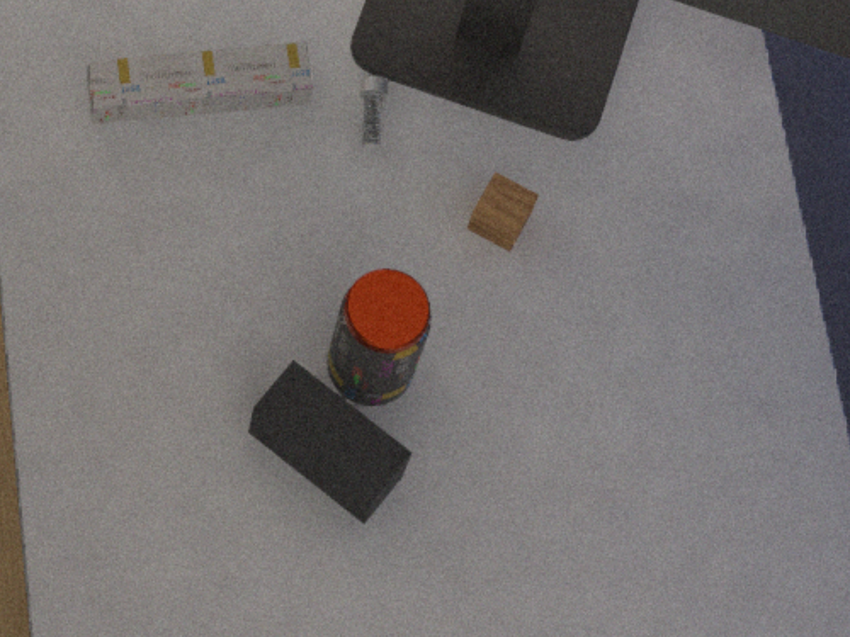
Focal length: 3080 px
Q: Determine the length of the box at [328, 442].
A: Approximately 0.4 ft
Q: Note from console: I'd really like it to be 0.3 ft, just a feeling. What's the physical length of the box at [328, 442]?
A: Approximately 0.4 ft
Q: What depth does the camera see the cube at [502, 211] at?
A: Approximately 8.3 ft
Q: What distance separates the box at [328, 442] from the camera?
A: Approximately 7.9 ft
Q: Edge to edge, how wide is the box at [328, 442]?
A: Approximately 0.2 ft
